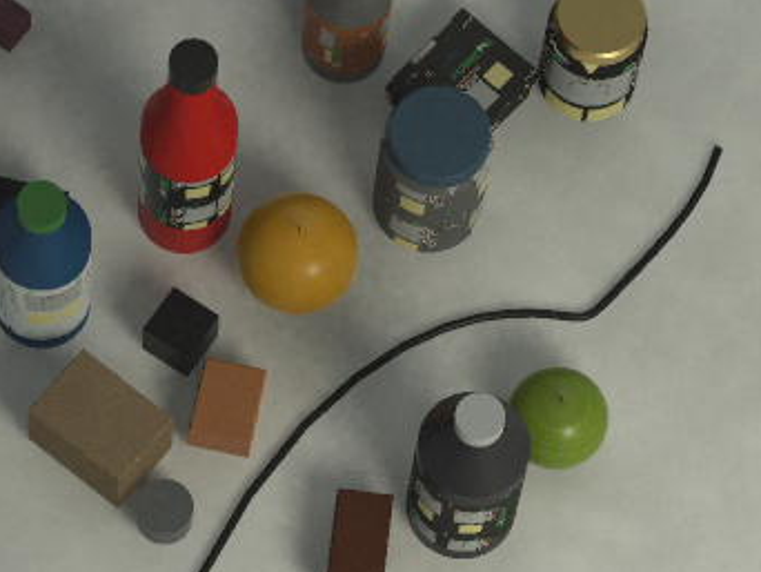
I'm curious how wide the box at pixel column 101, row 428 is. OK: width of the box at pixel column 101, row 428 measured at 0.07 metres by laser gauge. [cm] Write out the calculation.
Real size ≈ 7.0 cm (as stated)
No estimate is needed, so the answer is 7.0 cm.
